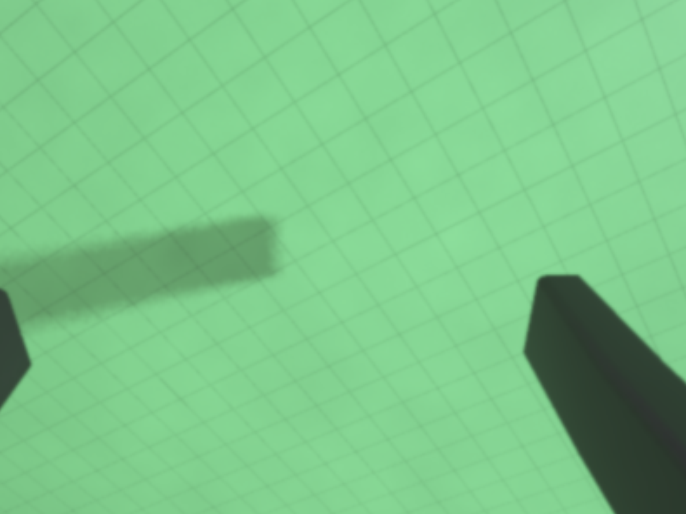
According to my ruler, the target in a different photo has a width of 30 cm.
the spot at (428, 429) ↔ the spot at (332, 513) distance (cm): 7
